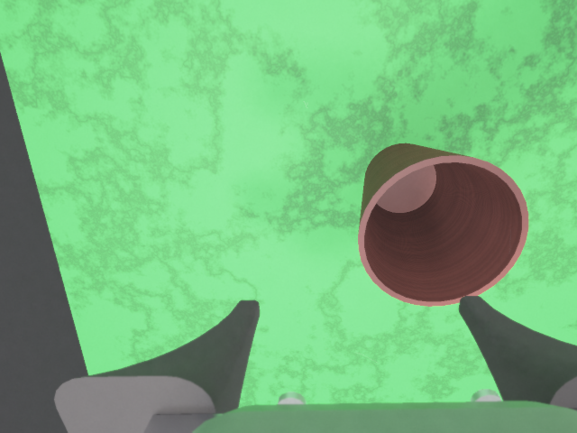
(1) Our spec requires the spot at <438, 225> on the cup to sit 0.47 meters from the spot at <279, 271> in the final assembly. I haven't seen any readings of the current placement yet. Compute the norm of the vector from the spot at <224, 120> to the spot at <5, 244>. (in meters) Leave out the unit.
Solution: 0.472
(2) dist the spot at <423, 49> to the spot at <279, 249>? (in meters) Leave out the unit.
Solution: 0.179
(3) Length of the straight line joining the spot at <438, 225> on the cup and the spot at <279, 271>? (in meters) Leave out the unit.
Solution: 0.136
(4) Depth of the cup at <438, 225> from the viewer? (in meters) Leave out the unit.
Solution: 0.205
